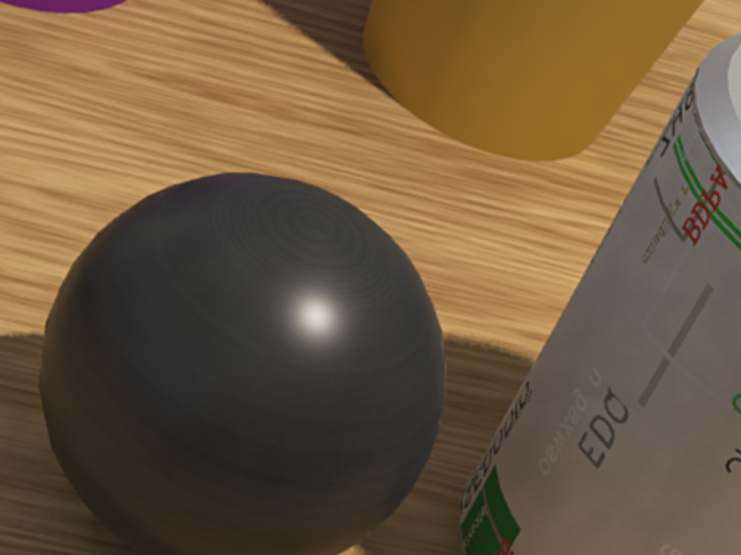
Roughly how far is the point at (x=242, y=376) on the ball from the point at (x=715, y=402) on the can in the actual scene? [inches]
~3.1 inches.
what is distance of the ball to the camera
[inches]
~20 inches.
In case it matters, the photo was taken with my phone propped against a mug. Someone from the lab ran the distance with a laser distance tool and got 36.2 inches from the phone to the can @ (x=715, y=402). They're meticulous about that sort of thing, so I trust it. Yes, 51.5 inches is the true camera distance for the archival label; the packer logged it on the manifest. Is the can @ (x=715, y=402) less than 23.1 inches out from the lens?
No.
